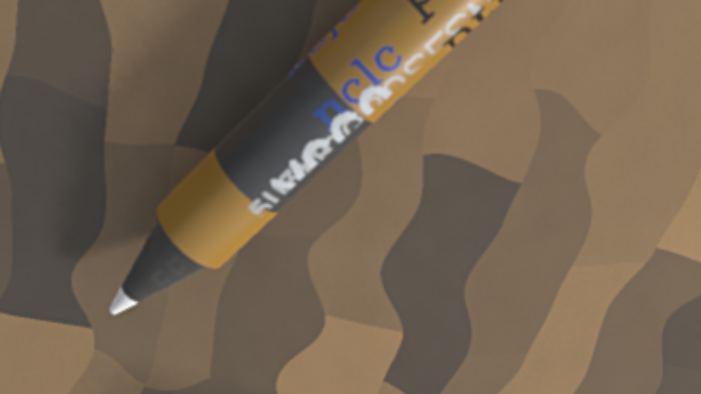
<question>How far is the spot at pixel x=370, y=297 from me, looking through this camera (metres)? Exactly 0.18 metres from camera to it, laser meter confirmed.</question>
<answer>0.18 metres</answer>
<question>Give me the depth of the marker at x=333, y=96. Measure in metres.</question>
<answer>0.14 metres</answer>
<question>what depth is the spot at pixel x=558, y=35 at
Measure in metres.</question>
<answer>0.16 metres</answer>
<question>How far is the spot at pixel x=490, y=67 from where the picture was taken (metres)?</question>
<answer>0.16 metres</answer>
